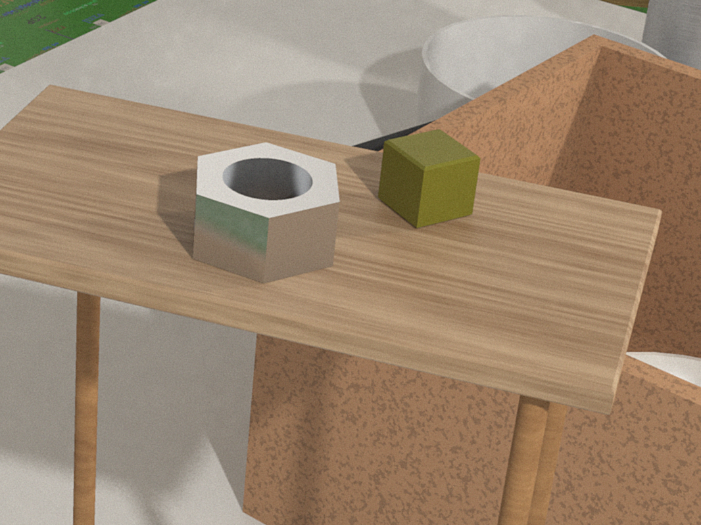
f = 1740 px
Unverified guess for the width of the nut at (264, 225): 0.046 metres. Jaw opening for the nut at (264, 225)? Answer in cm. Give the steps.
Distance ~ 46.7 cm
Endpoints: (194, 209), (337, 216)
Apparent size = sqrt((337 - 194)**2 + (216 - 209)**2) = 143 px
Physical size = distance * apparent size / focal length = 46.7 * 143 / 1740 = 3.8 cm
